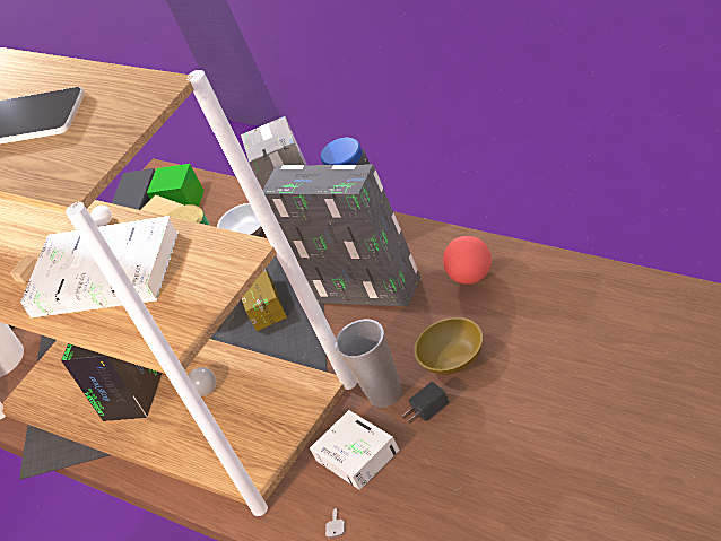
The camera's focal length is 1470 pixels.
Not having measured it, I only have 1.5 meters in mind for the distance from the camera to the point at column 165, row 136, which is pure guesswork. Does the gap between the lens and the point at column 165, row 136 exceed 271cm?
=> Yes.
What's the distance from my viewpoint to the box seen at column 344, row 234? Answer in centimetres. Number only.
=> 197
